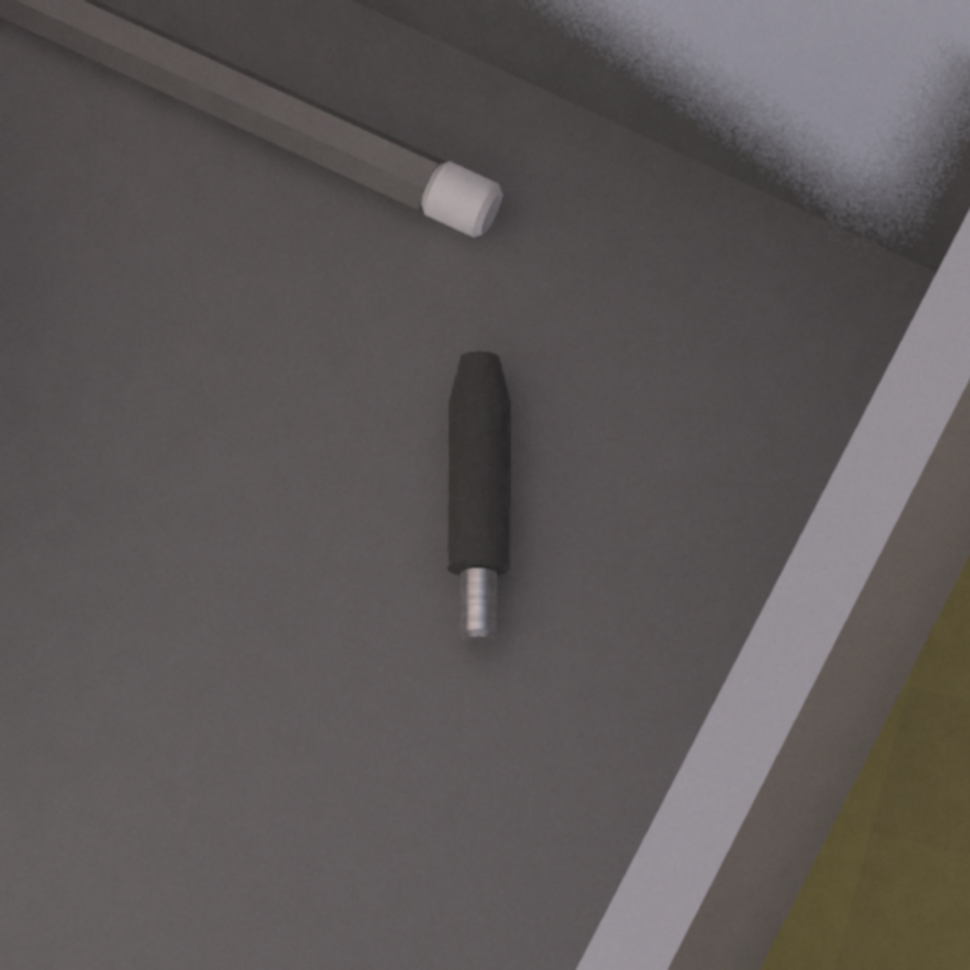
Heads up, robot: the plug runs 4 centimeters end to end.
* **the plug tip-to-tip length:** 4 centimeters
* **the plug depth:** 62 centimeters
